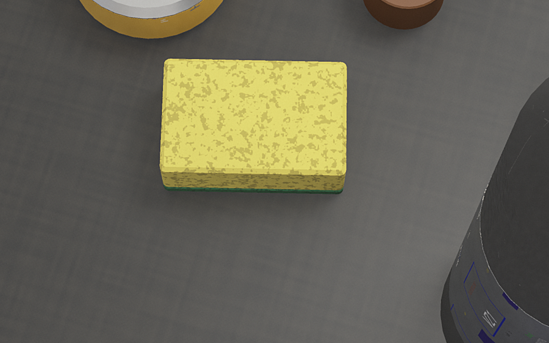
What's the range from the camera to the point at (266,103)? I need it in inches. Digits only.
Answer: 31.1
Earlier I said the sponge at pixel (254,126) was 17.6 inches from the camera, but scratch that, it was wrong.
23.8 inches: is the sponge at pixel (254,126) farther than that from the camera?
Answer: yes
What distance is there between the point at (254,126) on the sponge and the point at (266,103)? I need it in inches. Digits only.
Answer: 0.5
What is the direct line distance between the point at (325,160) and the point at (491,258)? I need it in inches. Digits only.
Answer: 6.5
